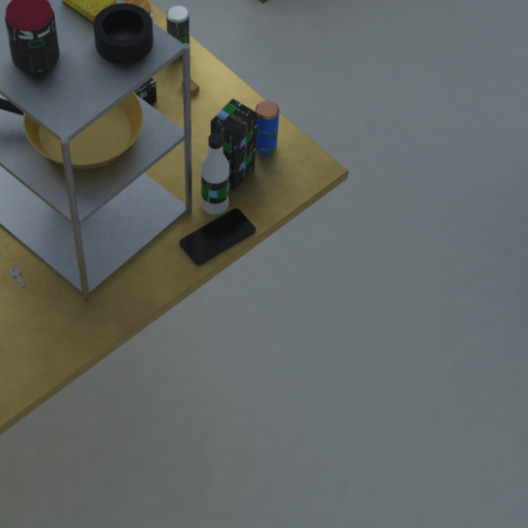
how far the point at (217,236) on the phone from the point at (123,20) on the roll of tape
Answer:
0.59 metres or so.
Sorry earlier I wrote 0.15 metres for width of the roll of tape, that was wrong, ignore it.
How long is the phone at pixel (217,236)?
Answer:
I'd say 0.16 metres.
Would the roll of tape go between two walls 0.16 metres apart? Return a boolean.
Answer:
true
